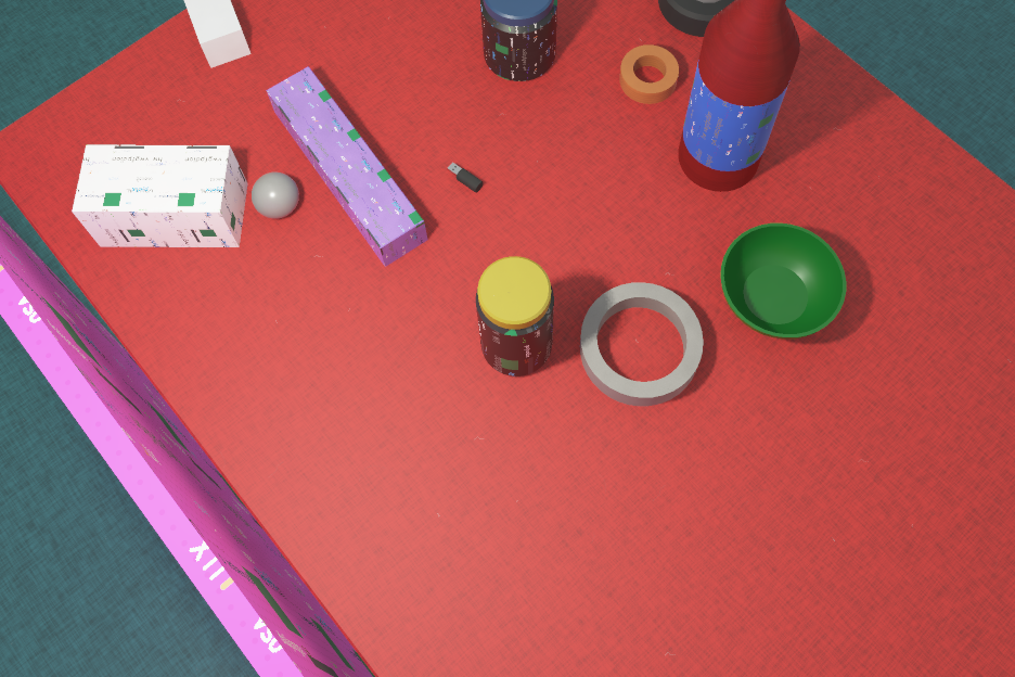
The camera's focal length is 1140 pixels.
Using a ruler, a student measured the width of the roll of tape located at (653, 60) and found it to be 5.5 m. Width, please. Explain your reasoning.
5.5 m can't be right, so I'll go by the picture.
Distance from the camera ≈ 109.9 cm
Opposite edges: (620, 68), (676, 80)
Size in pixels = √((676 - 620)² + (80 - 68)²) = 57 px
Actual size = distance from the camera · size in pixels / focal length = 109.9 · 57 / 1140 = 5.5 cm
